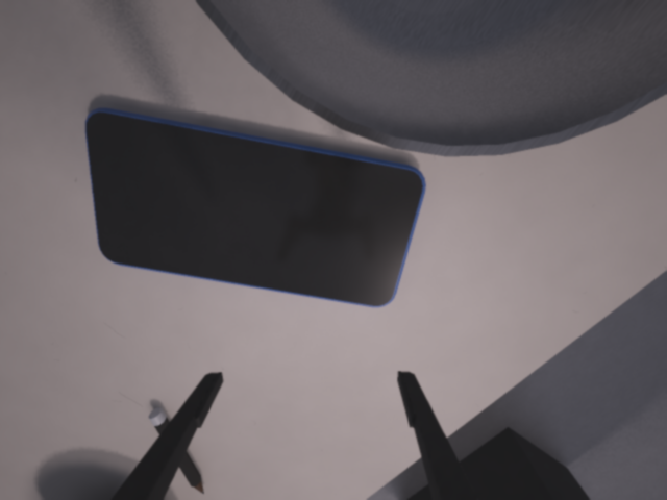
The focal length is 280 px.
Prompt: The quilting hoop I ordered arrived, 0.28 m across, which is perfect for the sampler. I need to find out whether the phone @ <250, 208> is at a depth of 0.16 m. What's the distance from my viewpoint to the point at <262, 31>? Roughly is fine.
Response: approx. 0.08 m

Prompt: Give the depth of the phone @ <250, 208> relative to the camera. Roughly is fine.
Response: approx. 0.13 m

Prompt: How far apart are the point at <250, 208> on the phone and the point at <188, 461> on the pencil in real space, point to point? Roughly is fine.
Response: approx. 0.2 m

